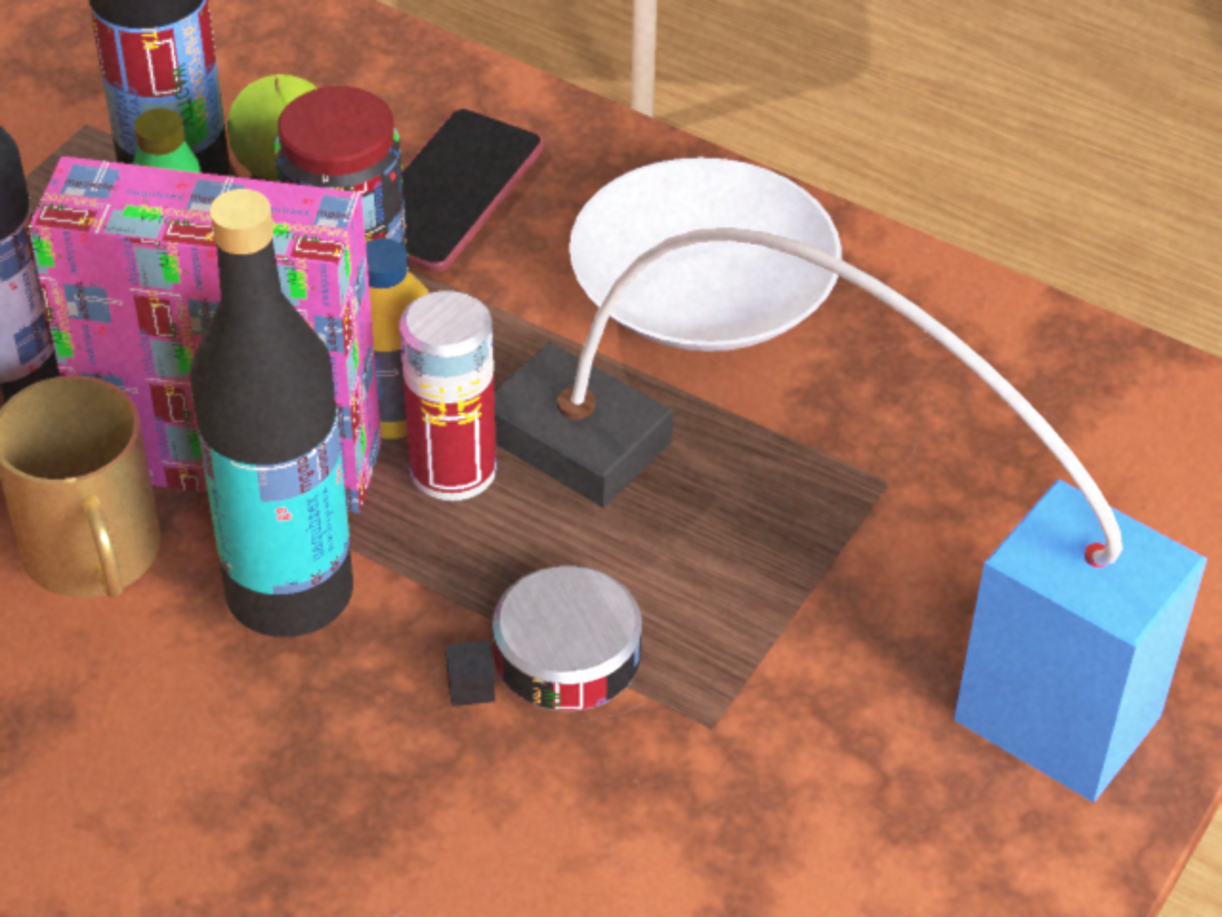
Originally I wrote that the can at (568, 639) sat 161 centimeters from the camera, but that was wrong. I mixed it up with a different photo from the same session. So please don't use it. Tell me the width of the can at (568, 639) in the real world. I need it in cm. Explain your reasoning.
Distance from the camera: about 143.1 cm
Edge pixels: (493, 638), (640, 638)
Size in pixels = 640 - 493 = 147 px
Focal length: about 2530 px
Physical size = distance from the camera * size in pixels / focal length = 143.1 * 147 / 2530 = 8.3 cm
